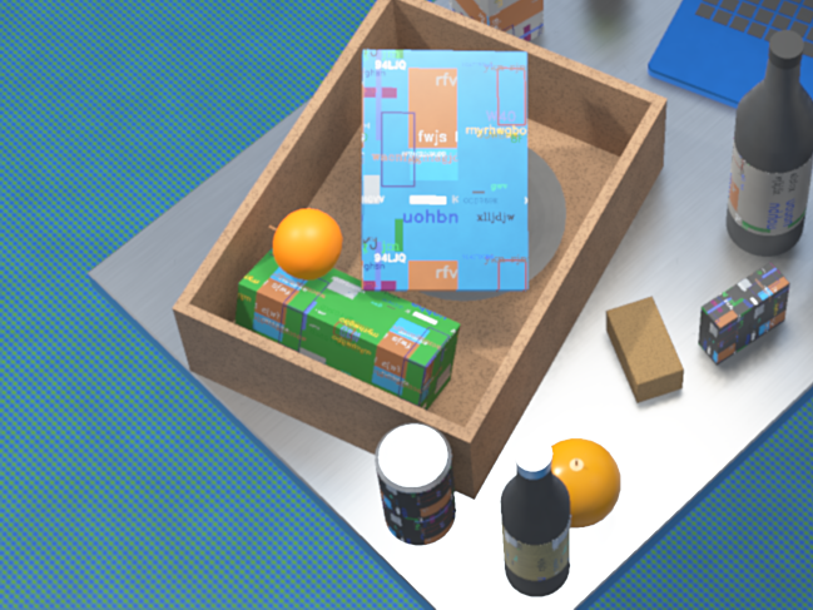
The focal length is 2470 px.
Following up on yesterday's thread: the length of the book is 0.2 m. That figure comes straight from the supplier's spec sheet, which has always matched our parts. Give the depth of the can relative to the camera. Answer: 1.9 m
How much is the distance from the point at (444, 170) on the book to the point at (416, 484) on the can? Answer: 0.3 m
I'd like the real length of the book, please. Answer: 0.2 m
